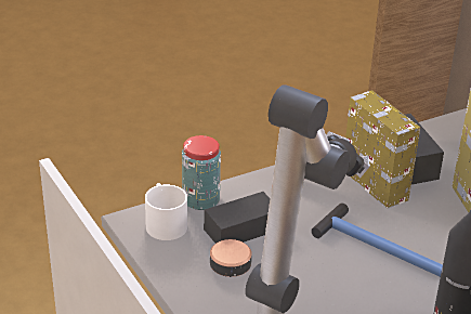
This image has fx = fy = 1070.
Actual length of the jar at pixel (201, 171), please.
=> 0.16 meters
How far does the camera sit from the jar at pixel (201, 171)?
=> 2.26 meters
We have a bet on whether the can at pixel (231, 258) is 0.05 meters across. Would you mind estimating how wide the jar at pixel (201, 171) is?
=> 0.08 meters
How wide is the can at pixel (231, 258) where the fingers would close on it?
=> 0.08 meters
